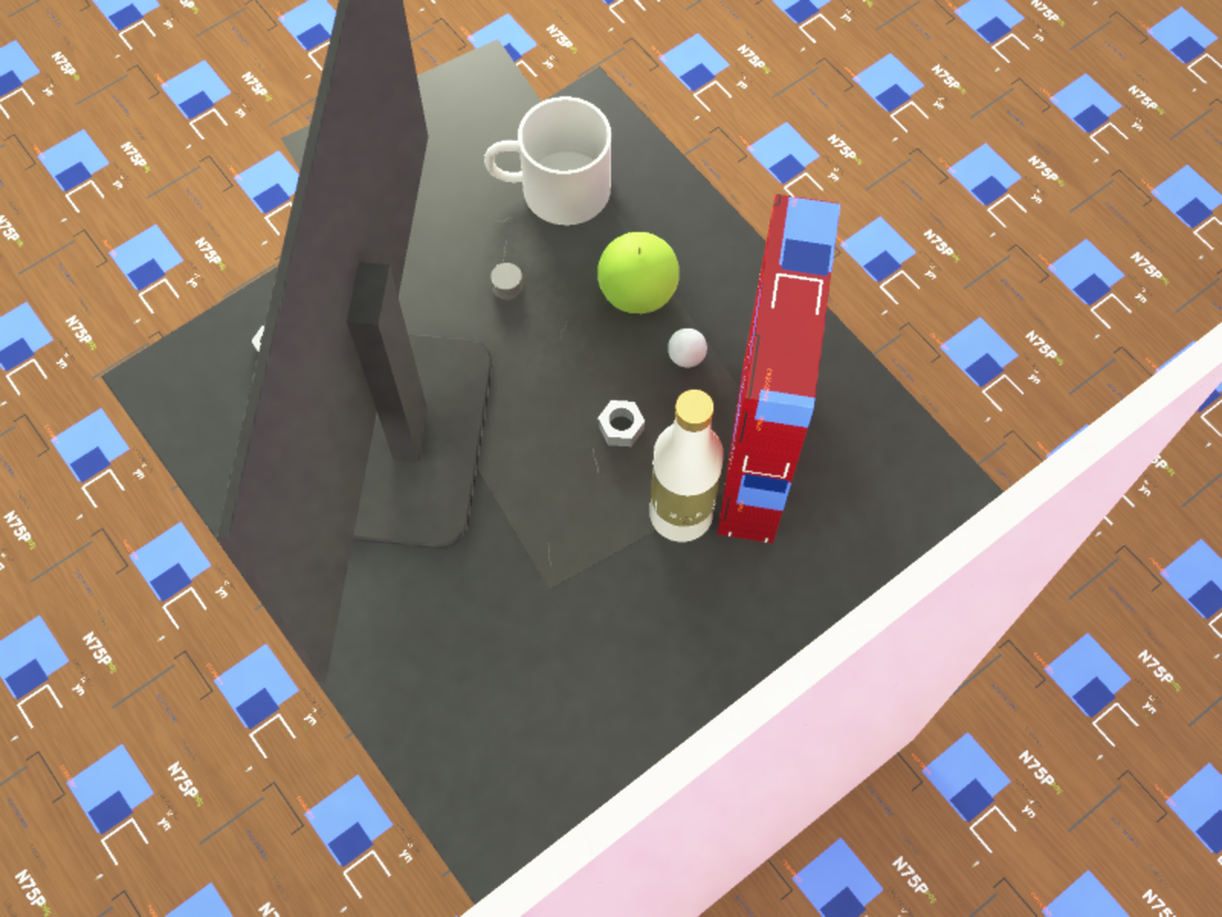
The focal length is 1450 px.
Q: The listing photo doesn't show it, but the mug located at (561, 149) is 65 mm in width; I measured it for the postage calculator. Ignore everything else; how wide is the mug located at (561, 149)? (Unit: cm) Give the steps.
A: Physical span ~ 6.5 cm, as given
There's nothing to calculate: the width is 6.5 cm.
